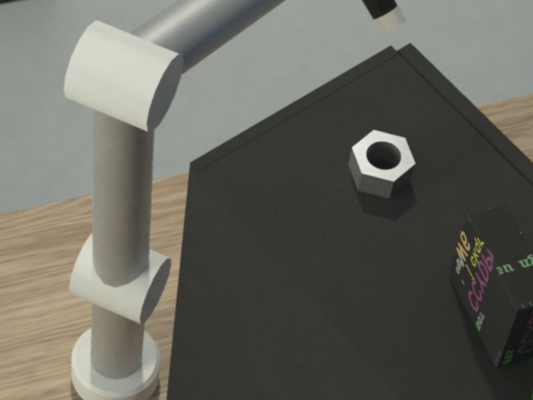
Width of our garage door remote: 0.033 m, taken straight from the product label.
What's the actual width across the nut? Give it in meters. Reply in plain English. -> Roughly 0.04 m.
